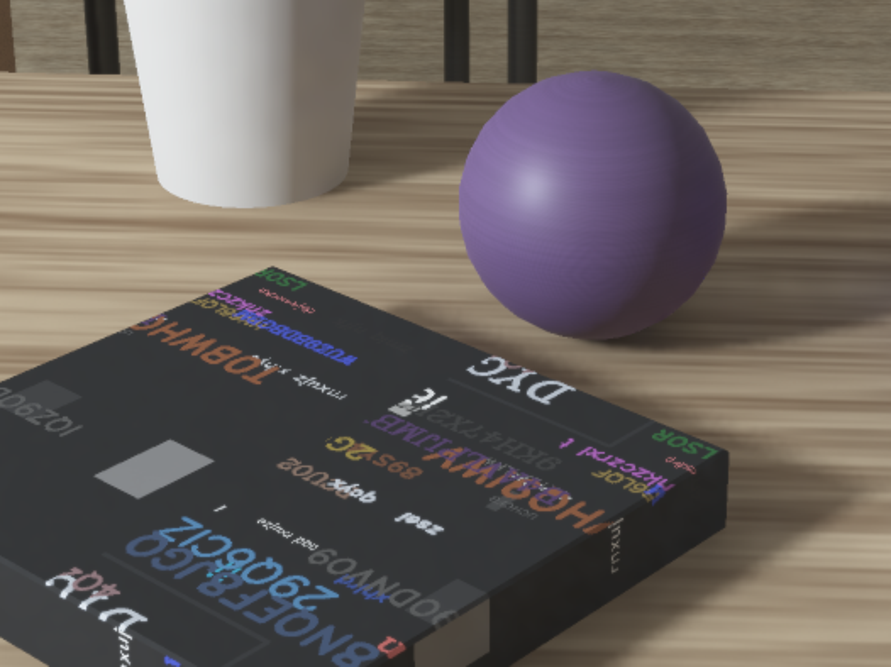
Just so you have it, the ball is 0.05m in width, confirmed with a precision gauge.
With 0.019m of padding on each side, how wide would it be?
That comes to 0.088m.

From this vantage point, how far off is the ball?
0.437m from the camera.

